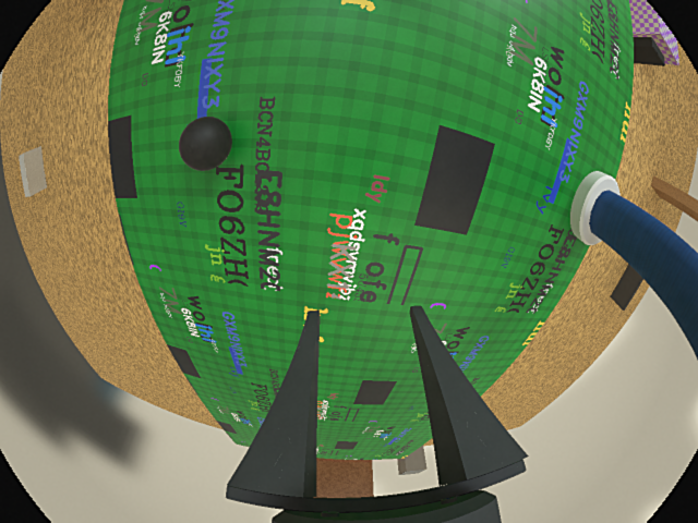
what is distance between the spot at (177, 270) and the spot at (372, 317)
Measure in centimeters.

23.3 cm

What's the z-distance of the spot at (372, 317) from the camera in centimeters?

27 cm

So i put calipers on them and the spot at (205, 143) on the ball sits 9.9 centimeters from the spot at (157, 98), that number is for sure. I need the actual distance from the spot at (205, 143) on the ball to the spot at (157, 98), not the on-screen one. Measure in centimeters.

9.9 cm

